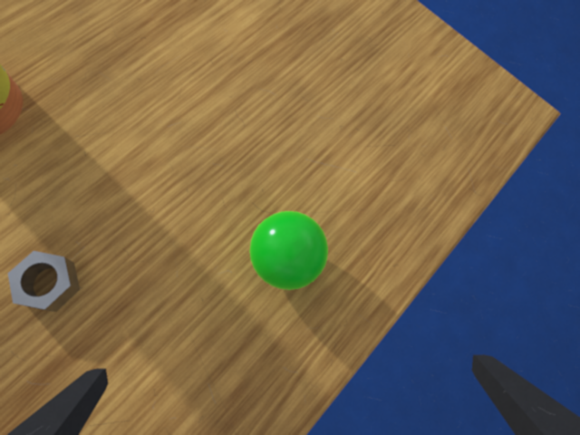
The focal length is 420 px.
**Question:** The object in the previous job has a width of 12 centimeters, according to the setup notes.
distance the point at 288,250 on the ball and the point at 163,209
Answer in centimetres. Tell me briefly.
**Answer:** My estimate is 8.2 centimetres.

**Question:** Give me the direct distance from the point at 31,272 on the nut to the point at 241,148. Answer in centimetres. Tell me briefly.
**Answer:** They're about 12.8 centimetres apart.

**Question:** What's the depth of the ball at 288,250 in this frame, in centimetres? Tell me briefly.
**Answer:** Looks like 19.3 centimetres.

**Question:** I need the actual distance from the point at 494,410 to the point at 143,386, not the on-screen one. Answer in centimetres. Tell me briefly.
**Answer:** Approximately 84.5 centimetres.

